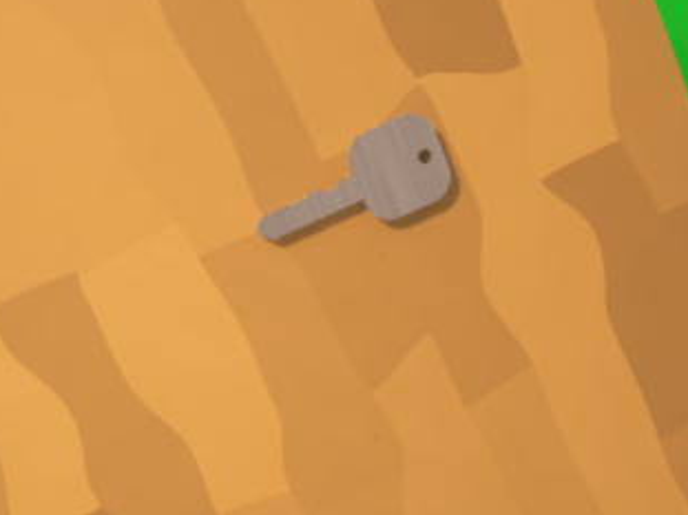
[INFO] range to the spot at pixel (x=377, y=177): 24 centimetres
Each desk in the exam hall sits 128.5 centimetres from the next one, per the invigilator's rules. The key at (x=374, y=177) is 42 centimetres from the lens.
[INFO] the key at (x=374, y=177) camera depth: 42 centimetres
